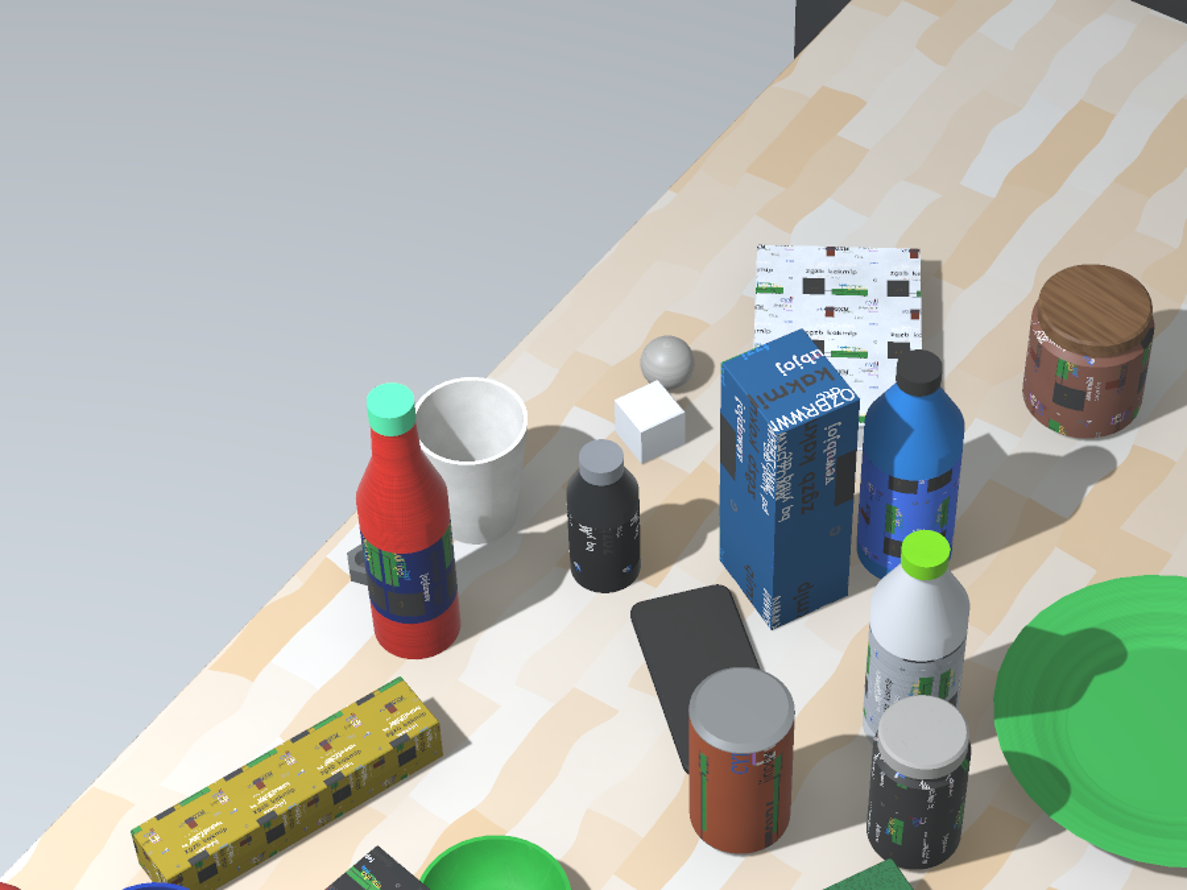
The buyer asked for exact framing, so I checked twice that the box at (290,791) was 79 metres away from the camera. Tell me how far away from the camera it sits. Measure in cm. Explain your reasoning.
79 metres can't be right, so I'll go by the picture.
Actual size ≈ 5.9 cm
Opposite edges: (266, 753), (311, 832)
Apparent size = √((311 − 266)² + (832 − 753)²) = 91 px
Focal length ≈ 2940 px
Distance = focal length × actual size ÷ apparent size = 2940 × 5.9 ÷ 91 = 190.6 cm
